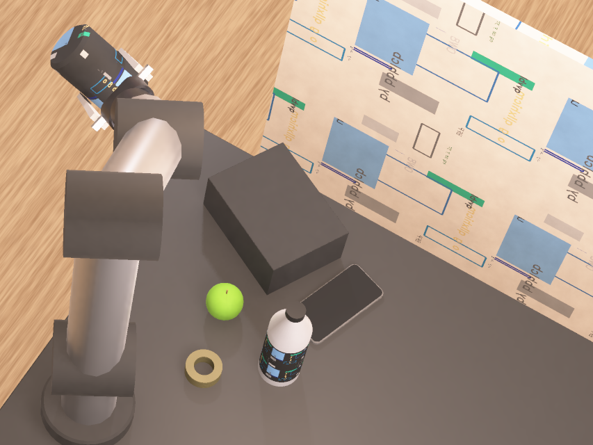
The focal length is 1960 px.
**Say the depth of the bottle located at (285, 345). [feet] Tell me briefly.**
9.7 ft, roughly.

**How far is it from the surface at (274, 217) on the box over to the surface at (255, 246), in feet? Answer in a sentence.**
That's roughly 0.2 ft.

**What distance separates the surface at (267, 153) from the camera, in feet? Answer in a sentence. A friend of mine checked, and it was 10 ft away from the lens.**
It's 10 ft away.

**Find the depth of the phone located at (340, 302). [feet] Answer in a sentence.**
The depth is 9.9 ft.

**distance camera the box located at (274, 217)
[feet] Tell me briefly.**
9.8 ft.

